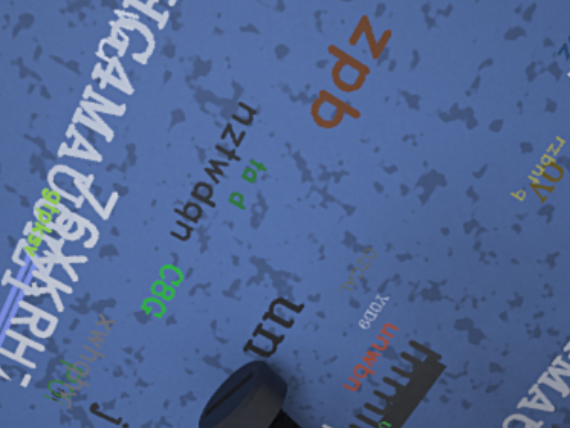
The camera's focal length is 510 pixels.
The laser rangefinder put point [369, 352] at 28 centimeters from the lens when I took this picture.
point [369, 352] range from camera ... 28 centimeters
